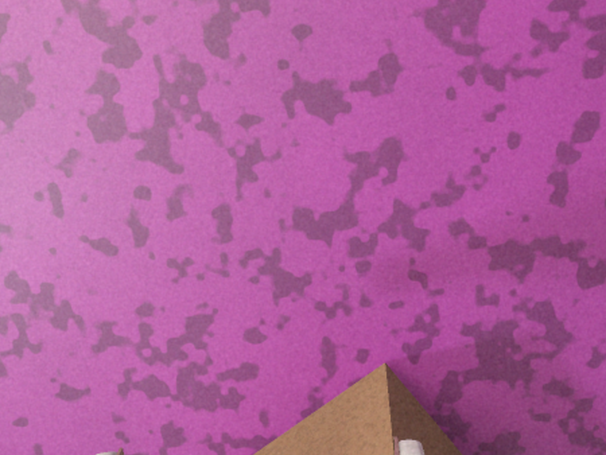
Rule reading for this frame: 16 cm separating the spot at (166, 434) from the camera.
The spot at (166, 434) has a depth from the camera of 16 cm.
